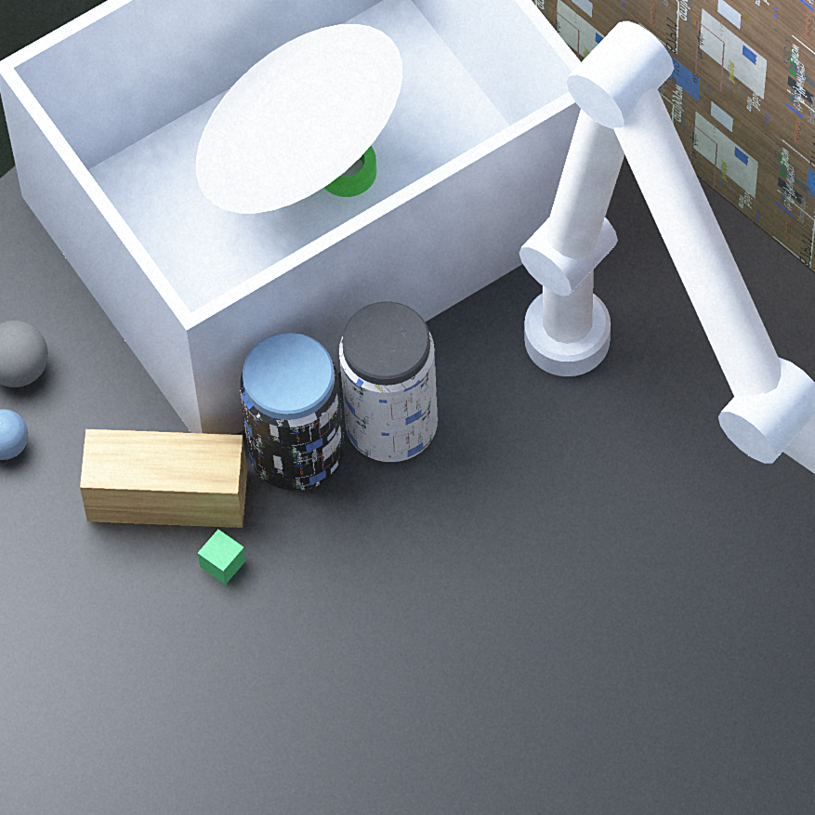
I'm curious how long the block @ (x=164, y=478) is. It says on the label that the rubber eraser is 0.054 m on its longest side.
Roughly 0.14 m.
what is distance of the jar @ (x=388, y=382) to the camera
Roughly 3.59 m.
